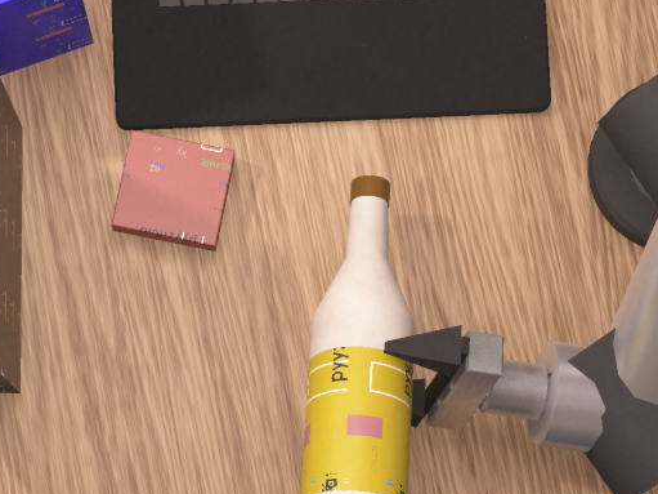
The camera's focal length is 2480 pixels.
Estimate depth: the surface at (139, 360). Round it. 1.9 m
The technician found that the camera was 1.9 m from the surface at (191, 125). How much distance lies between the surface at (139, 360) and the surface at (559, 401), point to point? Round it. 0.3 m
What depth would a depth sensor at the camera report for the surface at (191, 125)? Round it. 1.9 m
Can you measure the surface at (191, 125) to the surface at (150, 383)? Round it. 0.2 m
